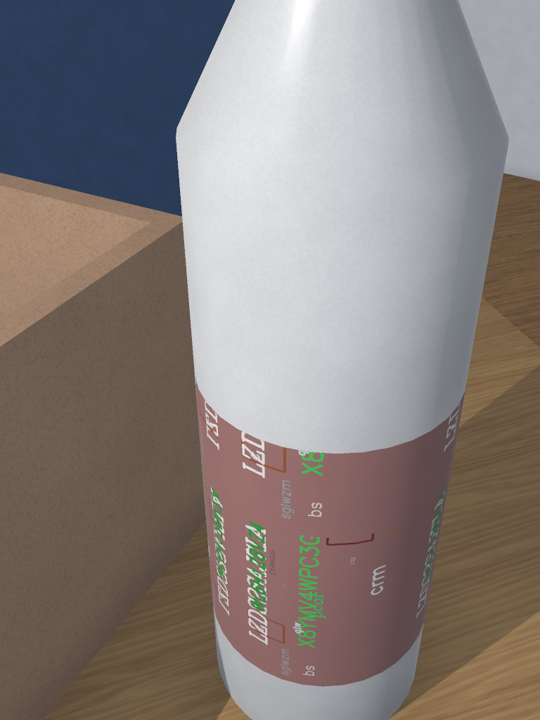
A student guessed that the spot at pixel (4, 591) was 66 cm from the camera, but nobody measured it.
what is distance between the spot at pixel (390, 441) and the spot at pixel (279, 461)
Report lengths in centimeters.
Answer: I'd say 3.2 cm.
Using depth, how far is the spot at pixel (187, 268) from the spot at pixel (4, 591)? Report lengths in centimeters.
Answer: Around 13.6 cm, point to point.
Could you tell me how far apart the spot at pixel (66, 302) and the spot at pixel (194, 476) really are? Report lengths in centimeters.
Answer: Just about 14.6 cm.
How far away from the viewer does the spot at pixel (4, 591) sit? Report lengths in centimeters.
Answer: Estimated at 26.9 cm.
